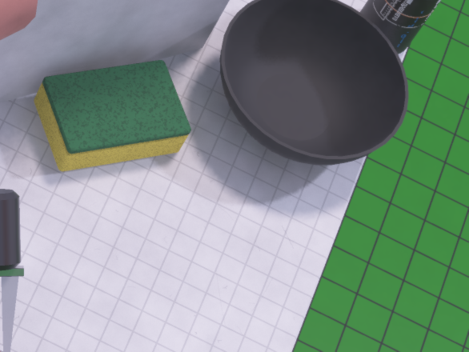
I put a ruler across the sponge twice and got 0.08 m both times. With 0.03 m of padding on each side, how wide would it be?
0.14 m
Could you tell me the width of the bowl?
0.17 m
